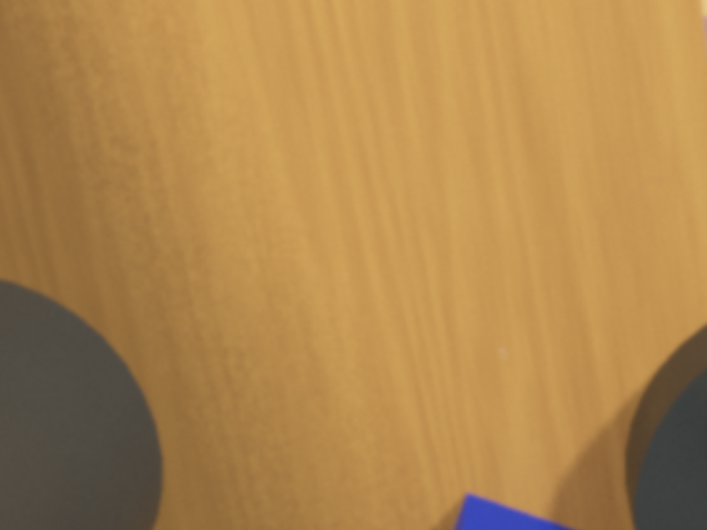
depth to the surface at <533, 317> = 18.4 centimetres
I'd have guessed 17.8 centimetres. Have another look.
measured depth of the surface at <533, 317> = 18.4 centimetres
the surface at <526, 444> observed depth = 18.9 centimetres
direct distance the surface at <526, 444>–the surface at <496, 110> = 5.8 centimetres
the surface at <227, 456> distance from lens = 19.8 centimetres
